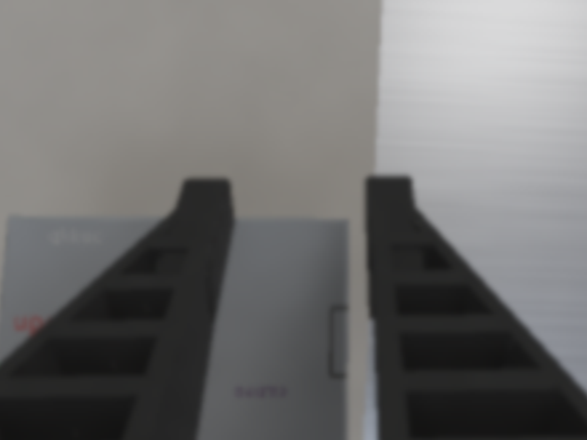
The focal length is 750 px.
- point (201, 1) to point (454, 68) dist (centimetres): 7.6
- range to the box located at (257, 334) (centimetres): 14.8
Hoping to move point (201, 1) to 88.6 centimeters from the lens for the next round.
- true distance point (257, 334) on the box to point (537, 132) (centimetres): 11
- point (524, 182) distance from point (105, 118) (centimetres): 12
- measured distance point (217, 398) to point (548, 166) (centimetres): 11.8
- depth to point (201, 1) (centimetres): 21.4
